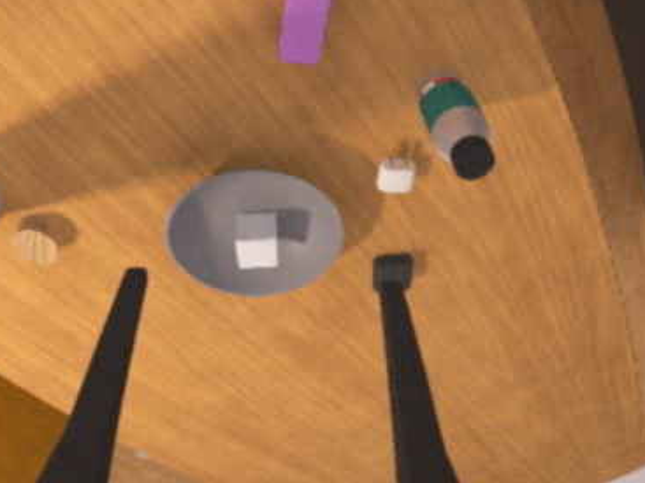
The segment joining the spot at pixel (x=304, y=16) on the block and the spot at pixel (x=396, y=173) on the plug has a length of 16.5 cm.
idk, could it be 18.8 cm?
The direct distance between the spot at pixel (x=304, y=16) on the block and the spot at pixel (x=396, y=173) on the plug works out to 16.5 cm.
